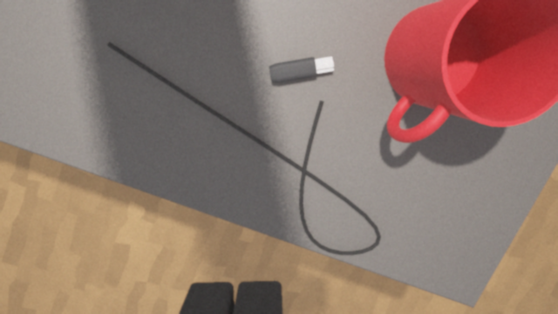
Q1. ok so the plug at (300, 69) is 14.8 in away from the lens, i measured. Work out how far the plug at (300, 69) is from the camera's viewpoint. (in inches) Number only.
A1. 14.8

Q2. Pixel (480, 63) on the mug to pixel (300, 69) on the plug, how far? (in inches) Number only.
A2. 7

